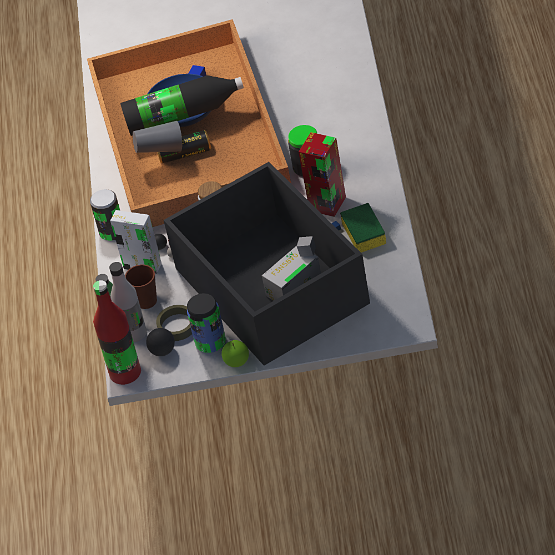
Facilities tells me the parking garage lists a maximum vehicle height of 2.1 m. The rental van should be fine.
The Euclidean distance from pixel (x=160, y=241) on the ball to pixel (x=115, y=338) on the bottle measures 0.4 m.
